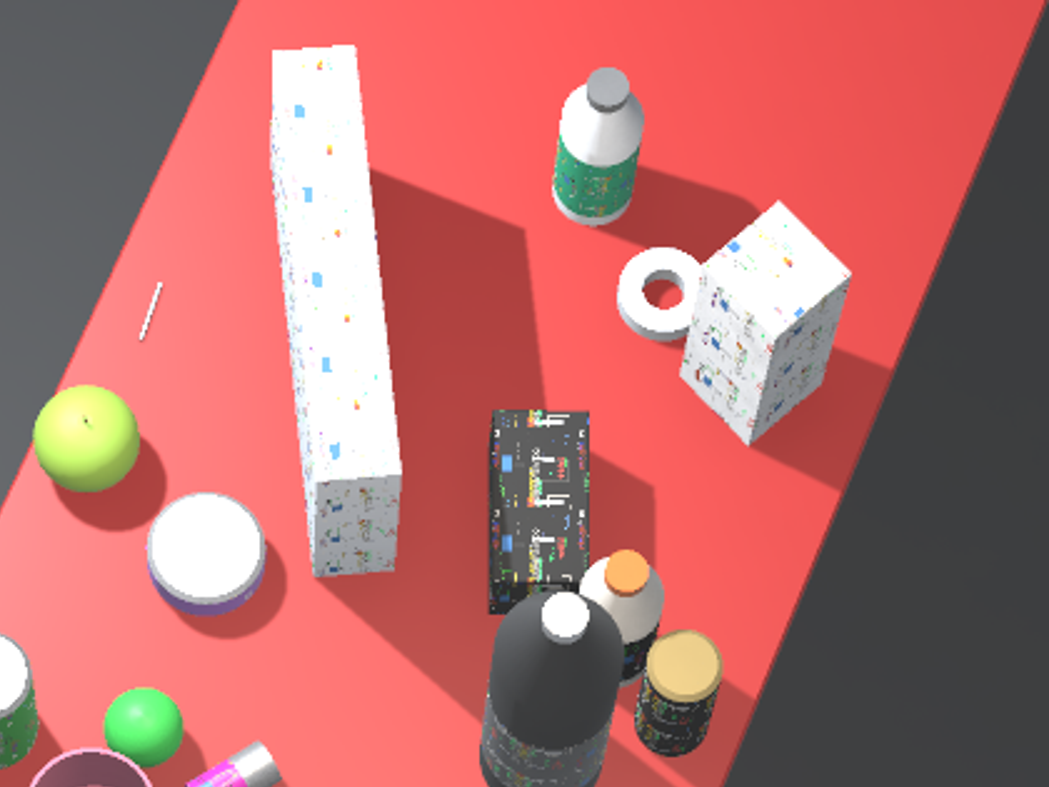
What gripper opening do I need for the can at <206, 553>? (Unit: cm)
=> 8 cm
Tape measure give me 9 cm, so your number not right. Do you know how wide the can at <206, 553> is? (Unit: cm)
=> 9 cm
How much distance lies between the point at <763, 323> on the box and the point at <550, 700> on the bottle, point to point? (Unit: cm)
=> 36 cm
